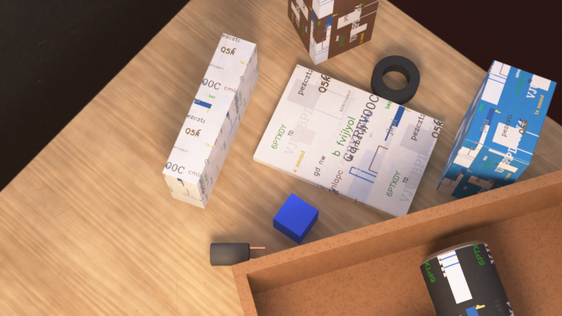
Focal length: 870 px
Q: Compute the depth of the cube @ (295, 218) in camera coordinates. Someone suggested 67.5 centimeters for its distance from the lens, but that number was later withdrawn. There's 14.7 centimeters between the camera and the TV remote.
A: roughly 92.7 centimeters
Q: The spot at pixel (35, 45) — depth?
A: roughly 108.5 centimeters
